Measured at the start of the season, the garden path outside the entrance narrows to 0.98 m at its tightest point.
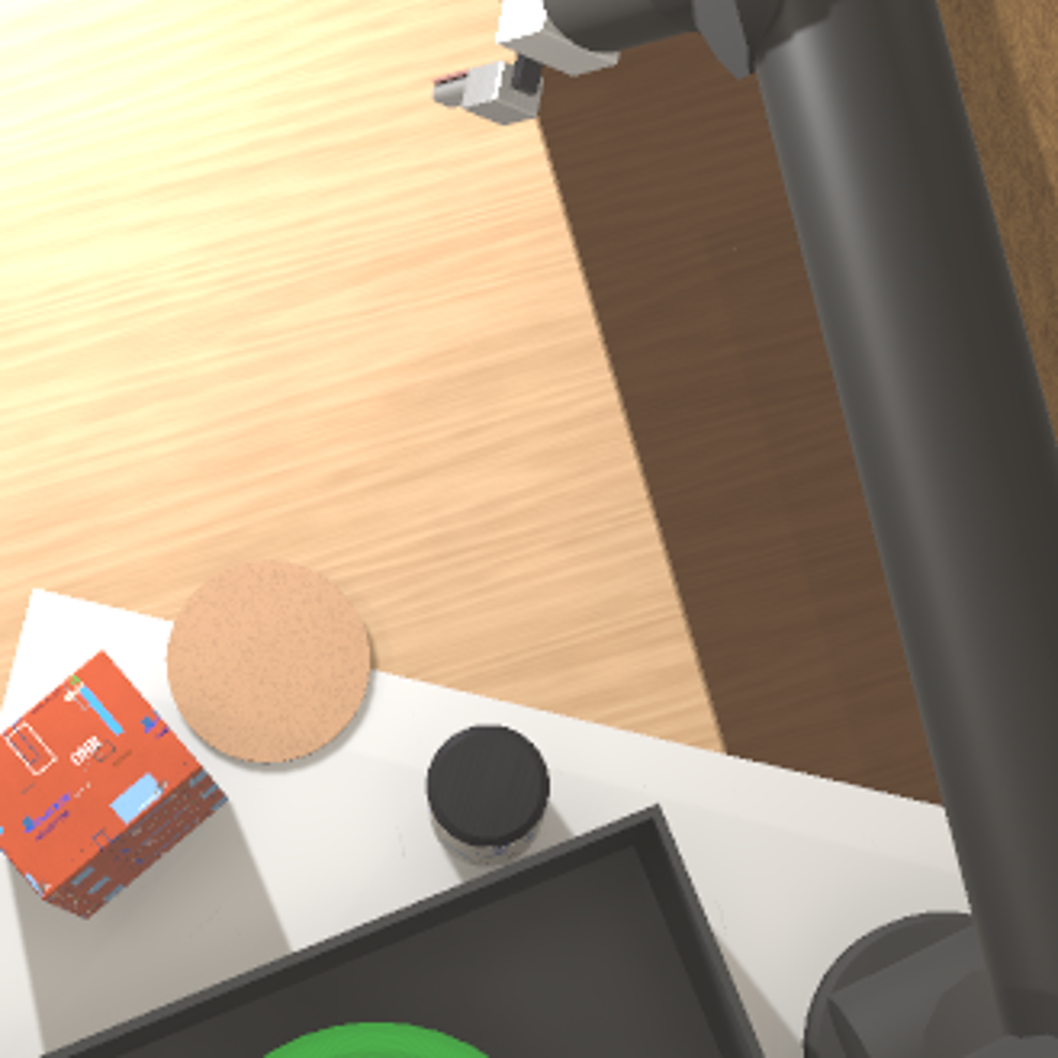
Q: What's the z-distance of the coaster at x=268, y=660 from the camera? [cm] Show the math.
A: True size ≈ 9.3 cm
Endpoints: (168, 660), (368, 660)
Size in the image = 368 - 168 = 200 px
Focal length ≈ 3450 px
Depth = focal length · true size / size in the image = 3450 · 9.3 / 200 = 160.4 cm
